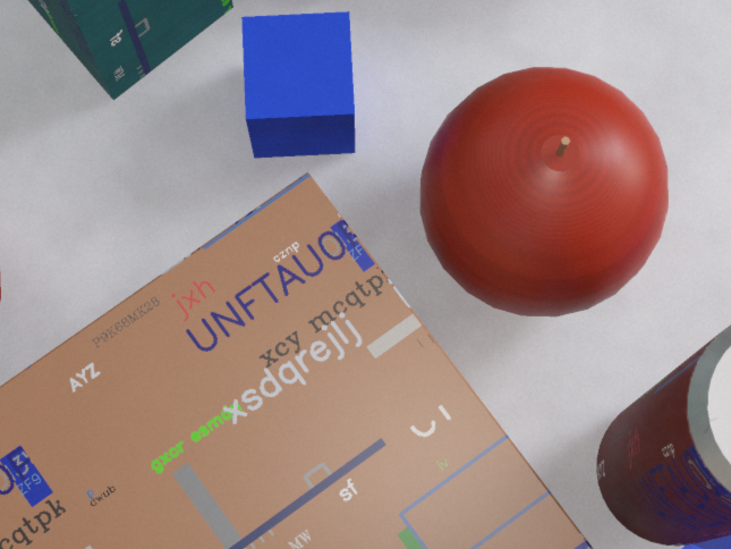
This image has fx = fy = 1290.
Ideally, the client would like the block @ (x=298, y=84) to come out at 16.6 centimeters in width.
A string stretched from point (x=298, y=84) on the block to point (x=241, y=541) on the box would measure 15.8 centimeters.
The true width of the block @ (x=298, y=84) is 3.7 centimeters.
